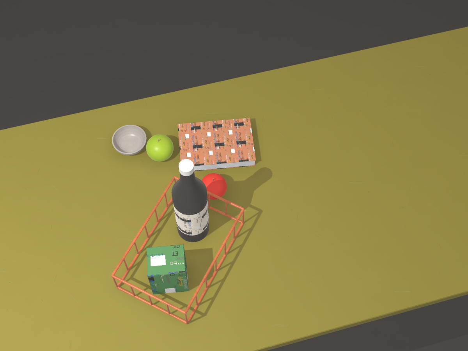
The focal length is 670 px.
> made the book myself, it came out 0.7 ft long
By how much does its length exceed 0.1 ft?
Going by the figure you gave, it's 0.6 ft.
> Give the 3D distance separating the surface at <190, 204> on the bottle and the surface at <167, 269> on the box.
Taking depth into account, the surface at <190, 204> on the bottle and the surface at <167, 269> on the box are 0.6 ft apart.
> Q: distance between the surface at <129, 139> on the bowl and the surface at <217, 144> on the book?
The Euclidean distance from the surface at <129, 139> on the bowl to the surface at <217, 144> on the book measures 0.9 ft.
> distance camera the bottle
Measured from the camera, the bottle is 5.3 ft away.
